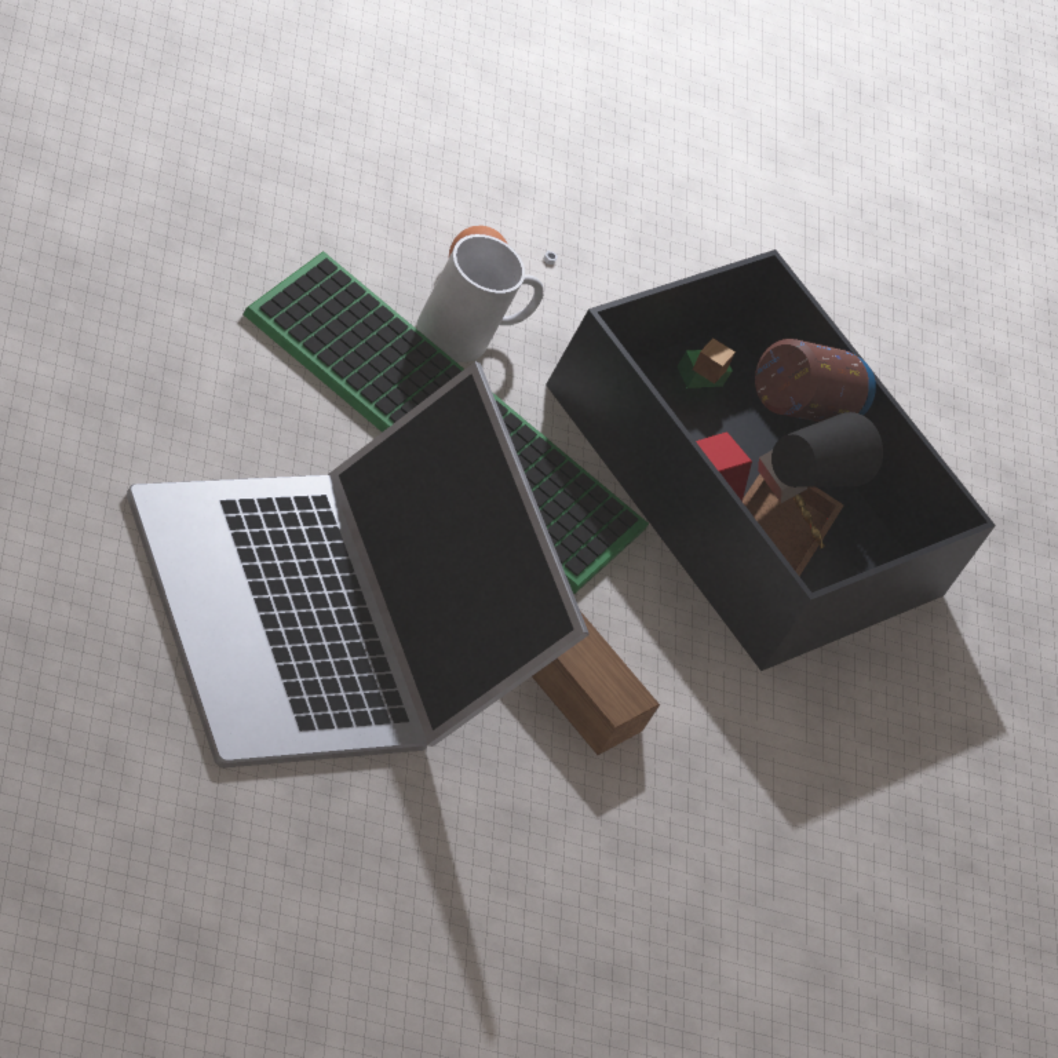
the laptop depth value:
3.48 metres
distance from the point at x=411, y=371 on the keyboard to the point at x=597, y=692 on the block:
0.42 metres
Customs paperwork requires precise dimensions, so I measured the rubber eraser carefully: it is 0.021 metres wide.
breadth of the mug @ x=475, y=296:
0.12 metres
